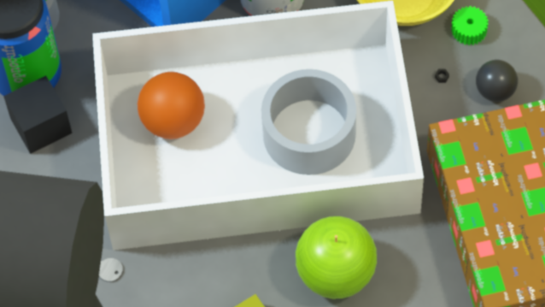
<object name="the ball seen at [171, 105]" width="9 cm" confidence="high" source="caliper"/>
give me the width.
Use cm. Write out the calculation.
Real span ~ 9.0 cm (as stated)
No estimate is needed, so the answer is 9.0 cm.
